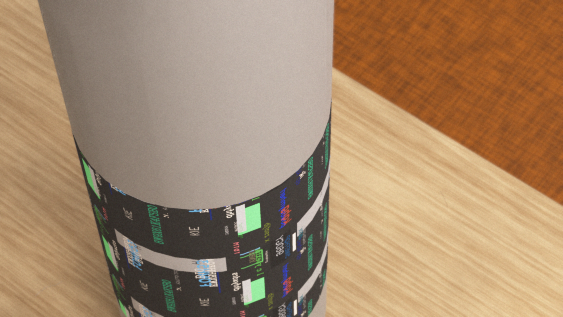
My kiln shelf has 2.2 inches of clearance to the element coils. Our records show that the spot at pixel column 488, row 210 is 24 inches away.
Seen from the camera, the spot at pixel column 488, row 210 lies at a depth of 24 inches.
